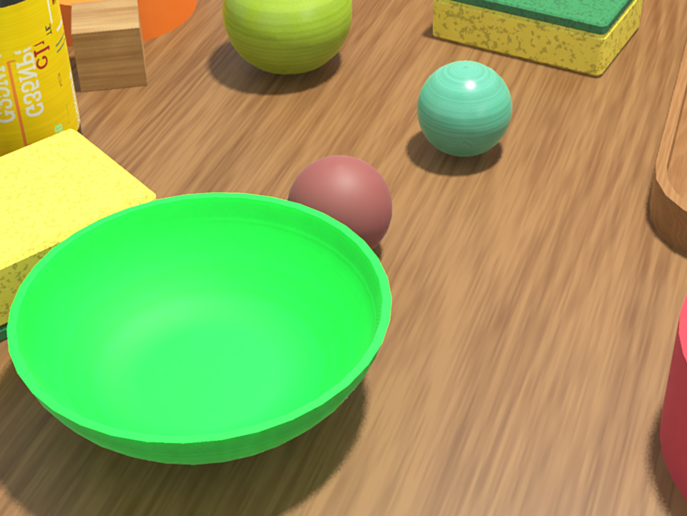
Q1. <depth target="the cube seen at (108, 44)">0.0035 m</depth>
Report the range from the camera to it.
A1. About 0.619 m, going by the photo. Is 0.0035 m a typo?

